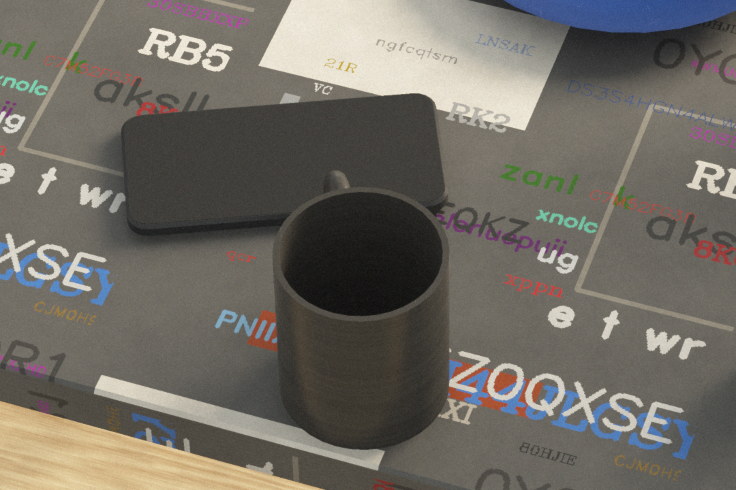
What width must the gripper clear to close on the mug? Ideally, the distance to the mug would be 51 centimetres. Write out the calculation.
Distance from the camera ≈ 163.0 cm
Edges: (275, 310), (449, 310)
Apparent size = 449 − 275 = 174 px
Focal length ≈ 3620 px
Actual size = distance from the camera × apparent size / focal length = 163.0 × 174 / 3620 = 7.8 cm
